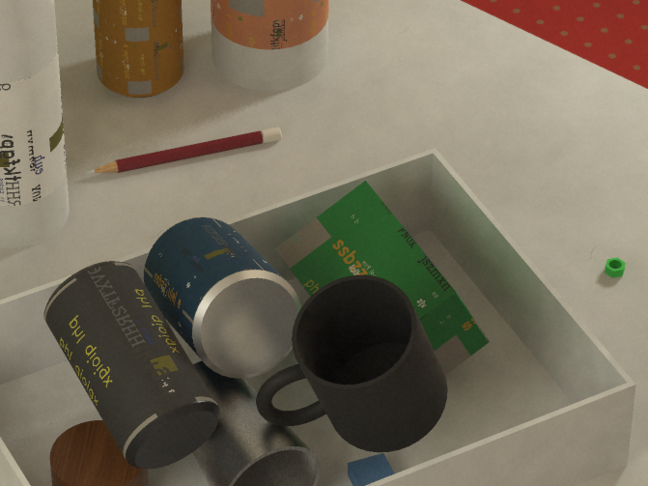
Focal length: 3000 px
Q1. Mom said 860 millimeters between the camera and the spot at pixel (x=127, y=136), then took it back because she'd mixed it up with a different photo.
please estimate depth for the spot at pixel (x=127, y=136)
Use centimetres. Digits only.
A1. 220

